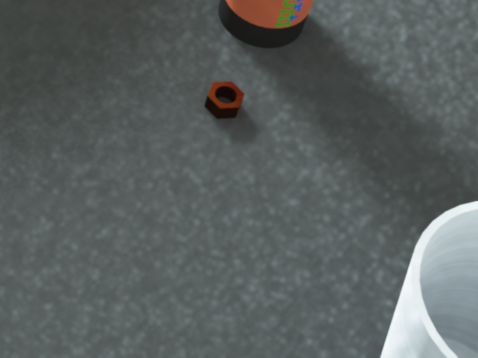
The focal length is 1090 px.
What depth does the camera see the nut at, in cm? About 52.8 cm
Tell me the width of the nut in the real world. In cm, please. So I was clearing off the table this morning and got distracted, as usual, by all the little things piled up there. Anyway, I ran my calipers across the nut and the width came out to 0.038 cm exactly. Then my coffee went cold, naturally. Roughly 1.7 cm. The 0.038 cm figure must have the wrong number or unit.
